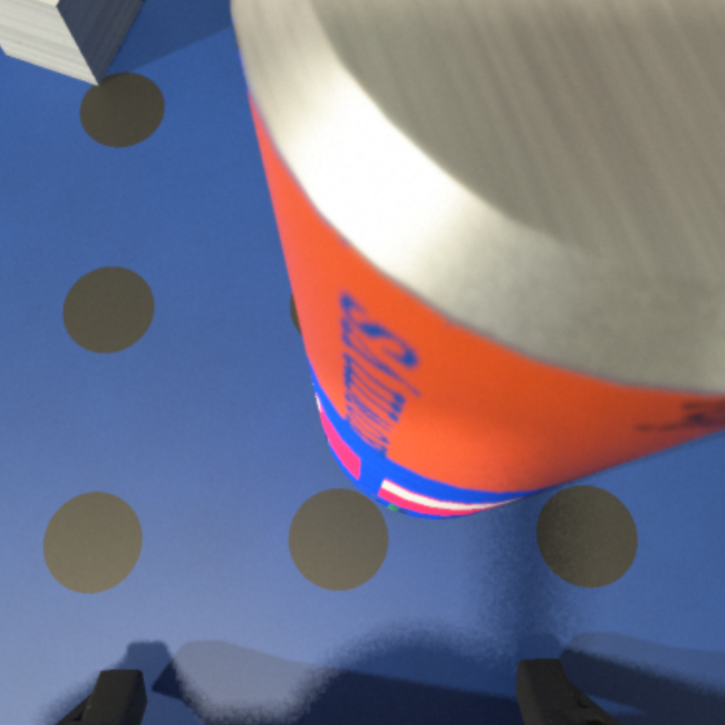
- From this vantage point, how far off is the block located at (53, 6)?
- 6.4 inches
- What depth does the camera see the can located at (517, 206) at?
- 1.3 inches
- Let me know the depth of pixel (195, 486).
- 6.4 inches
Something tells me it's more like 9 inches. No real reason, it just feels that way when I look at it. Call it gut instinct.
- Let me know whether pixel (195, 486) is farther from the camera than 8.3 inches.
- no
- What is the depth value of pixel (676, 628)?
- 6.1 inches
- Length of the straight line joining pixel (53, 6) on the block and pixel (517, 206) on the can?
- 6.7 inches
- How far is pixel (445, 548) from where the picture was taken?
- 6.3 inches
